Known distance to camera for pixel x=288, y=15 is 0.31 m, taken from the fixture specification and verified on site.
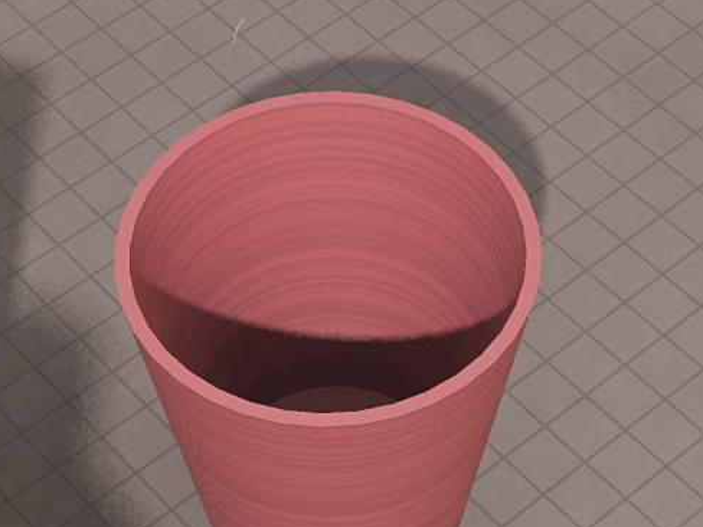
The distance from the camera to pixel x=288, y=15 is 0.31 m.
